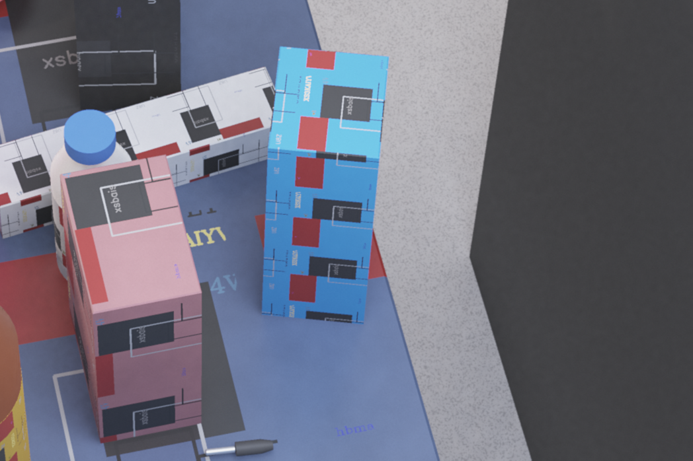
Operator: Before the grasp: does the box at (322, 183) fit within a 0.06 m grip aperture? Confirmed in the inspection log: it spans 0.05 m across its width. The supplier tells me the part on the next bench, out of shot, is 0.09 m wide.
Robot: Yes.
